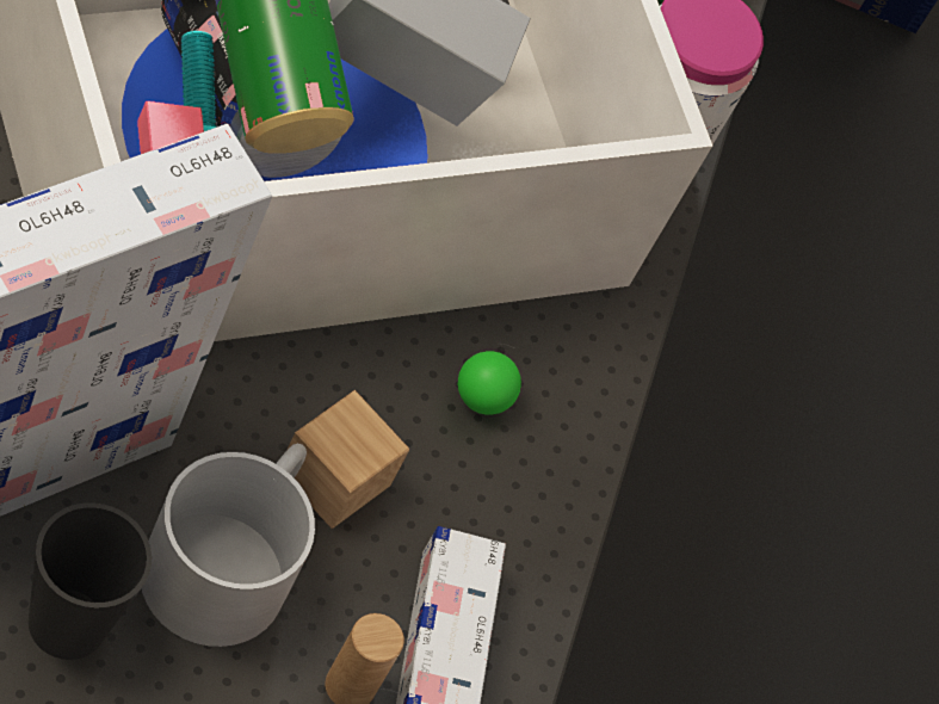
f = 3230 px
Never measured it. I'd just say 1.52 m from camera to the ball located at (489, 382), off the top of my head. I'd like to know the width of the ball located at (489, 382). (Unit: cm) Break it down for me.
Depth ≈ 202.2 cm
Edge pixels: (458, 382), (520, 382)
Size in pixels = 520 - 458 = 62 px
Real size = depth · size in pixels / focal length = 202.2 · 62 / 3230 = 3.9 cm
